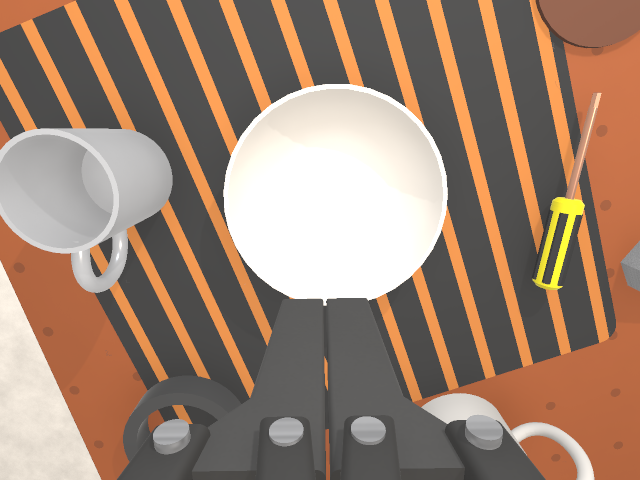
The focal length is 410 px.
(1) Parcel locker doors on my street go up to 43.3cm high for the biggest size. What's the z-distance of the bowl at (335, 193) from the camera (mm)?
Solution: 306
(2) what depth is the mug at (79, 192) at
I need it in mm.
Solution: 294
